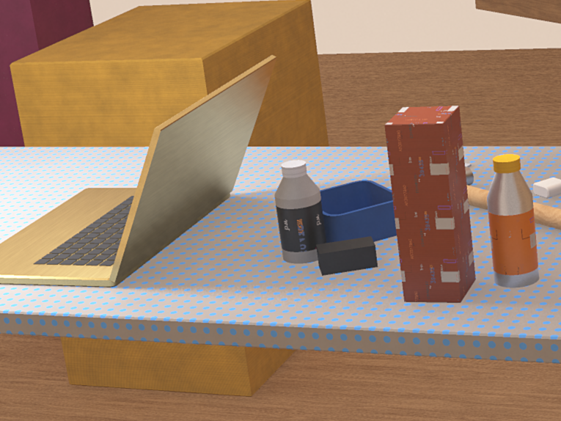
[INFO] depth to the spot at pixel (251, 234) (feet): 6.5
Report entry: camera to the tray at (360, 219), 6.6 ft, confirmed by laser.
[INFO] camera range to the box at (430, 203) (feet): 5.8
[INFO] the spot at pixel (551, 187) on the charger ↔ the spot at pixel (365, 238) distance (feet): 1
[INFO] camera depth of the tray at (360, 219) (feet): 6.6
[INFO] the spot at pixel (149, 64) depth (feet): 11.5
